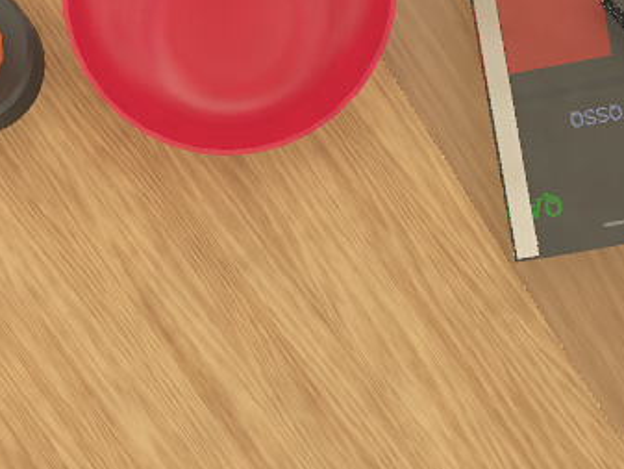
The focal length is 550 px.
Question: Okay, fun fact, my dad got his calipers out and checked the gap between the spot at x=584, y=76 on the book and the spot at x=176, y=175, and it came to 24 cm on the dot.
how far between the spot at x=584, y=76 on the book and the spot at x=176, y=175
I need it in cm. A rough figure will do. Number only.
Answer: 24

